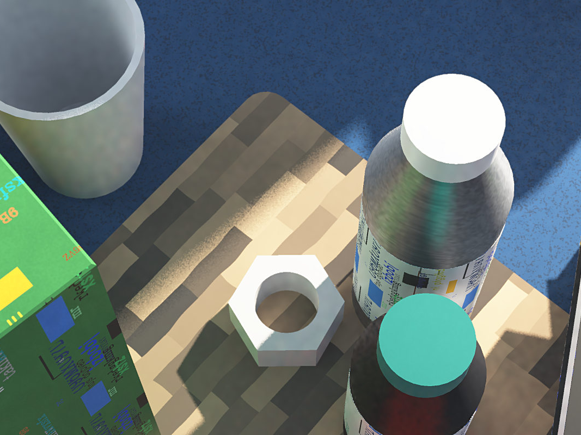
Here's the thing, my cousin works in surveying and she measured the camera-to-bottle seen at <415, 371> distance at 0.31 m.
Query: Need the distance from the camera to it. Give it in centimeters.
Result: That's 31 cm.
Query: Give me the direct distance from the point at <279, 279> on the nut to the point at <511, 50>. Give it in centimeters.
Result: It comes to 11.8 cm.
